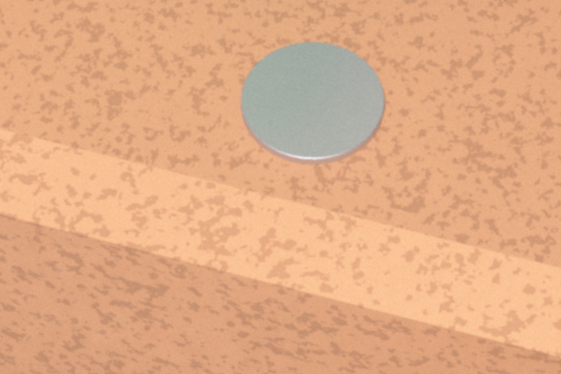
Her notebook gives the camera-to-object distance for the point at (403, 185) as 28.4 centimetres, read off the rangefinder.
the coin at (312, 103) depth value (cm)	29
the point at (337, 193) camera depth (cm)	28.3
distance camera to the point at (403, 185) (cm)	28.4
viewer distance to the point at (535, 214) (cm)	28.1
